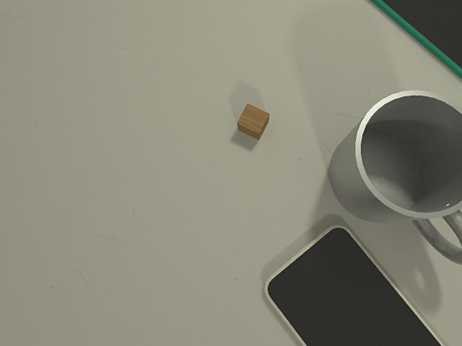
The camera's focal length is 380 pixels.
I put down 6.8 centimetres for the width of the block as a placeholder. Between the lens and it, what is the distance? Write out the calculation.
Real span: about 1.8 cm
Endpoints: (241, 115), (264, 127)
Span in pixels = sqrt((264 - 241)^2 + (127 - 115)^2) = 26 px
Depth = focal length * real span / span in pixels = 380 * 1.8 / 26 = 26.3 cm
